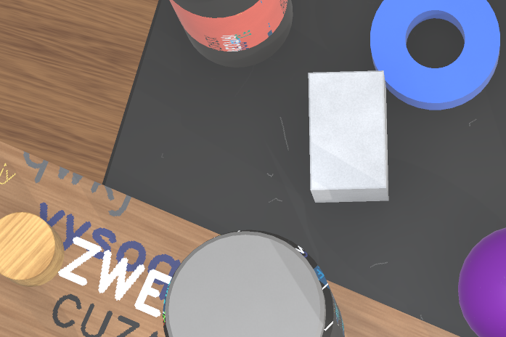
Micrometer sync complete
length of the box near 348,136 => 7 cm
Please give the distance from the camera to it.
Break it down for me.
True size = 7.0 cm (your figure)
Edge pixels: (346, 72), (349, 201)
Apparent size = sqrt((349 - 346)**2 + (201 - 72)**2) = 129 px
Focal length ~ 2400 px
Depth = focal length * true size / apparent size = 2400 * 7.0 / 129 = 130.2 cm
